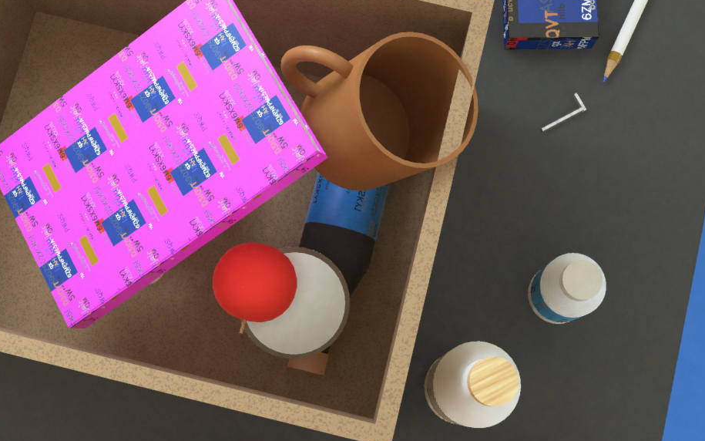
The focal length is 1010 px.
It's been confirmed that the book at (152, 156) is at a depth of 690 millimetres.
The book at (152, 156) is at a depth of 690 millimetres.
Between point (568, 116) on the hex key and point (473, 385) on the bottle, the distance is 349 millimetres.
